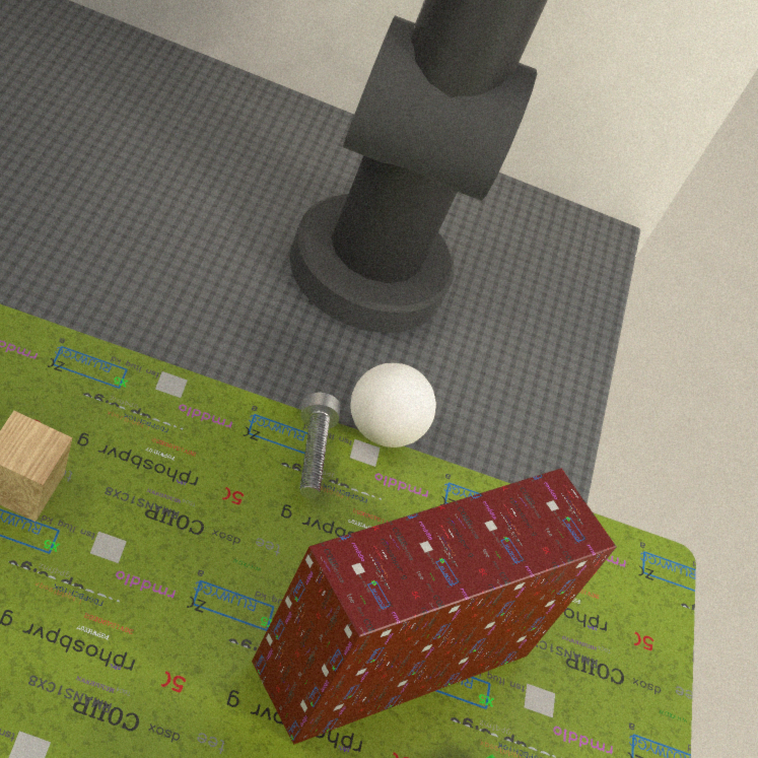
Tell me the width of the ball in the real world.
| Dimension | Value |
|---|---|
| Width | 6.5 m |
I think there's been a mix-up: it looks like 6.5cm, not 6.5 m.
